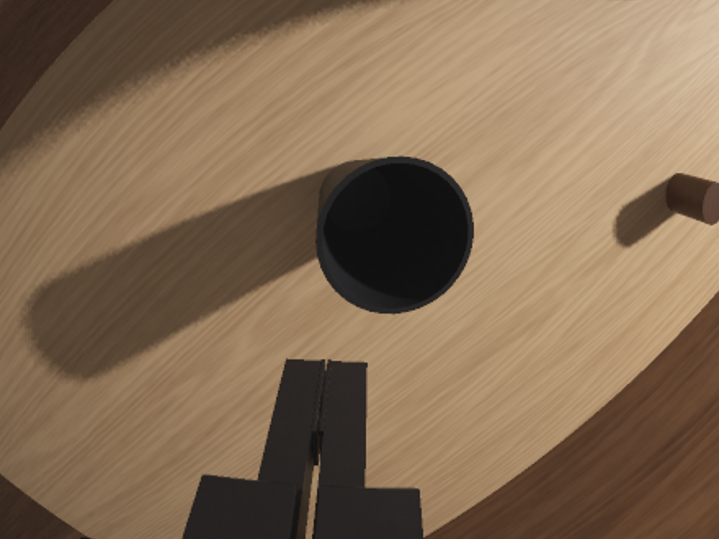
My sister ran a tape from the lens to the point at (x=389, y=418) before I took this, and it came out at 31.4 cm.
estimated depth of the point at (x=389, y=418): 31.4 cm
